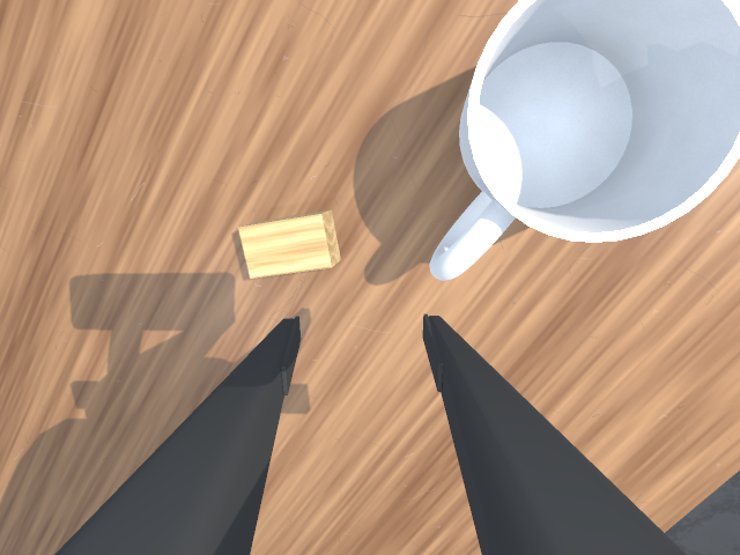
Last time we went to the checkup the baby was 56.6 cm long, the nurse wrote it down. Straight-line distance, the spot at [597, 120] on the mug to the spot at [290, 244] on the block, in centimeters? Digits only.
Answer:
14.7
